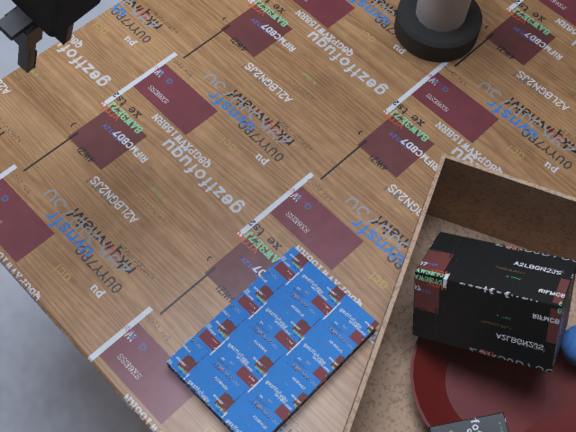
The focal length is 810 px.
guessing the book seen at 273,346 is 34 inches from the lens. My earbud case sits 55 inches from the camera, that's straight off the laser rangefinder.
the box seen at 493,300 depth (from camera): 29 inches
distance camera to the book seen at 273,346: 32 inches
